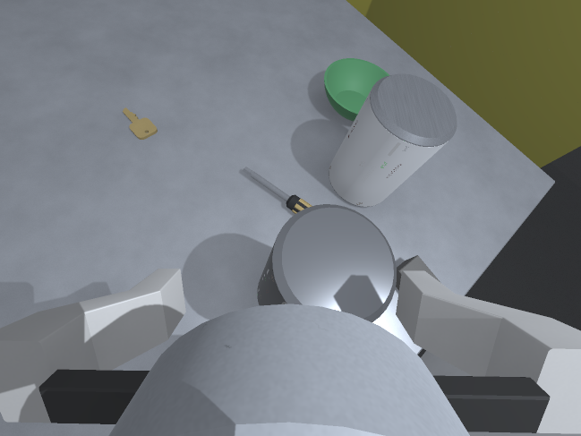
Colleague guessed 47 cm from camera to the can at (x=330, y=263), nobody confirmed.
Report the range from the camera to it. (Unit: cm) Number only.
12.6
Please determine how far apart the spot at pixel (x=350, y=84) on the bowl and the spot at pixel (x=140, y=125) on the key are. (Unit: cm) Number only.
26.7
